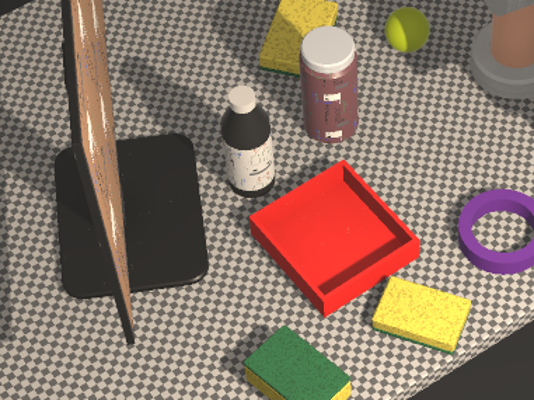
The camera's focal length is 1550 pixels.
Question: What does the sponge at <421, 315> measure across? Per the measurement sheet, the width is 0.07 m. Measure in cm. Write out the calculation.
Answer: Real size = 7.0 cm, as given
Answer: 7.0 cm
